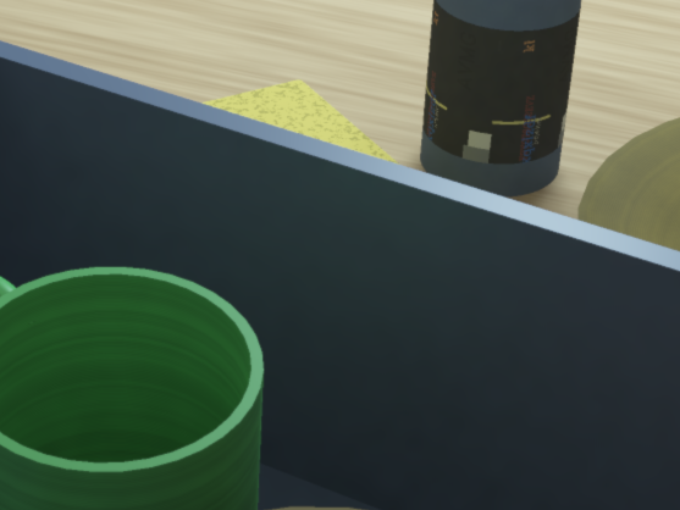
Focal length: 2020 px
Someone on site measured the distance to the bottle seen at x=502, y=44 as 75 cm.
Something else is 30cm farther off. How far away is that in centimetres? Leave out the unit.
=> 105
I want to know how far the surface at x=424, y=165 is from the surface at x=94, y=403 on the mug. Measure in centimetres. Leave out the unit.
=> 27.3
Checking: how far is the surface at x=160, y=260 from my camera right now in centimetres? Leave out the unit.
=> 61.6
